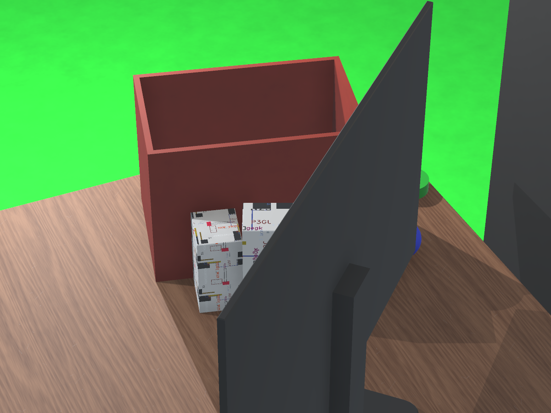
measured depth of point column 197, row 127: 2.17 m
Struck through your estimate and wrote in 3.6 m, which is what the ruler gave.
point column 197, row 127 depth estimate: 3.6 m
